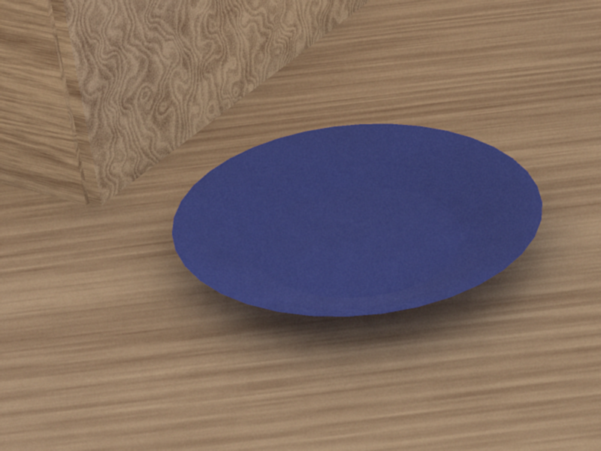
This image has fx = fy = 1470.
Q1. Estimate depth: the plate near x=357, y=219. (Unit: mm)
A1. About 812 mm.

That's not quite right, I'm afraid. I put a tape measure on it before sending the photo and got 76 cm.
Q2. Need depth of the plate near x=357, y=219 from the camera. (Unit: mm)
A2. 760 mm.

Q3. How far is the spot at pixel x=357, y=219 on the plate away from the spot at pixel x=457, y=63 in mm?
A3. About 197 mm.

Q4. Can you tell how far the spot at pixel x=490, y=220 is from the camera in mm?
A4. About 736 mm.

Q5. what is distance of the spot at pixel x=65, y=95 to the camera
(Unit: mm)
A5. About 773 mm.

